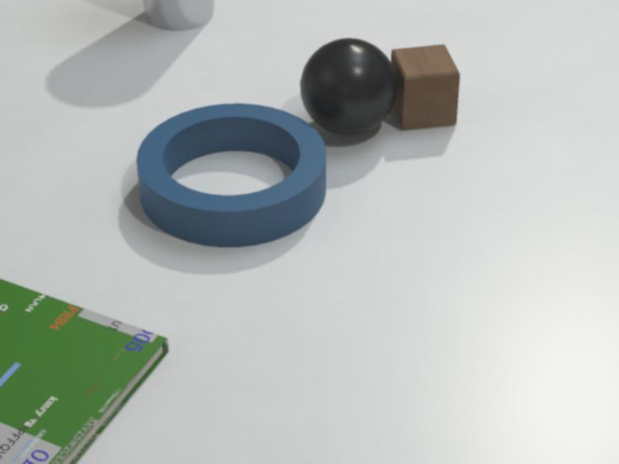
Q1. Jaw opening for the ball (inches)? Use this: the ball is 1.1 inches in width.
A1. 1.1 inches.

